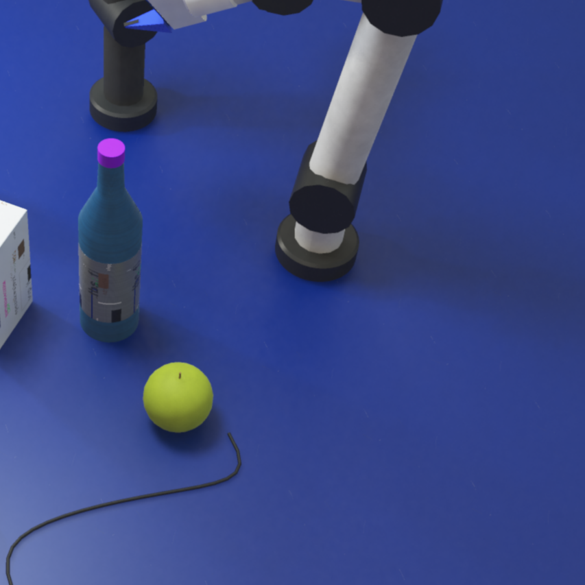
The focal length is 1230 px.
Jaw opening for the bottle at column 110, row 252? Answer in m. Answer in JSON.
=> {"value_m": 0.07}
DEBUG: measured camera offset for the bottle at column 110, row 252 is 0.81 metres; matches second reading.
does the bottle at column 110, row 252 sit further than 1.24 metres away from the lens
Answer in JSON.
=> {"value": false}
